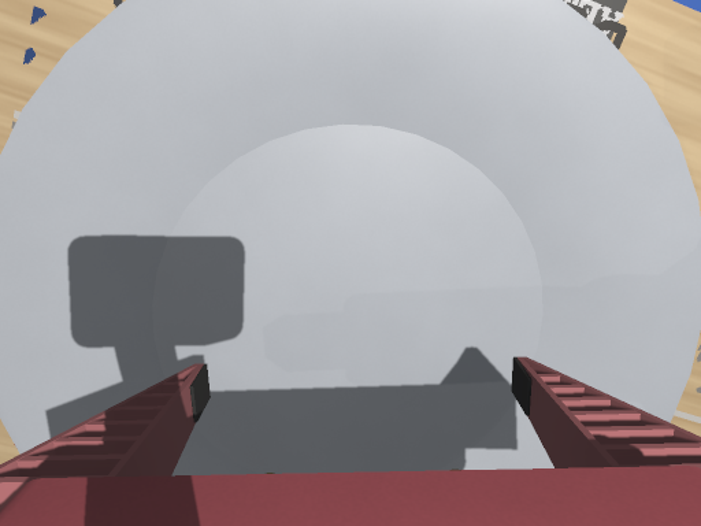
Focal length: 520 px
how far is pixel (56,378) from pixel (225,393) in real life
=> 58 millimetres
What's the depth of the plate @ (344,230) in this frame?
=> 185 millimetres
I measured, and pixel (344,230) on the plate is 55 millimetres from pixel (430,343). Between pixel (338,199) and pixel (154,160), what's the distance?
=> 63 millimetres
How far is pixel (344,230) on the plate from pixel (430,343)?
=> 55 millimetres
